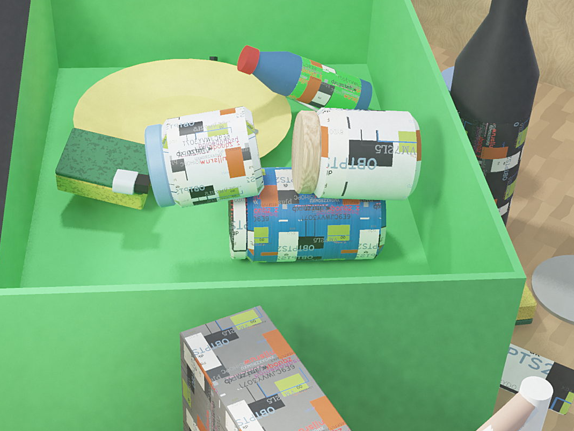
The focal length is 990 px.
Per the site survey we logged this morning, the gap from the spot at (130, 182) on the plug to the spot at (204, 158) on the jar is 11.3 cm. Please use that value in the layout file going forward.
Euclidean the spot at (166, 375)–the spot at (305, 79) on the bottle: 41.3 cm
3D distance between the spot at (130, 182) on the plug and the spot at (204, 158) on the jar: 11.3 cm
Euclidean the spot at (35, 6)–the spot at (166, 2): 16.4 cm
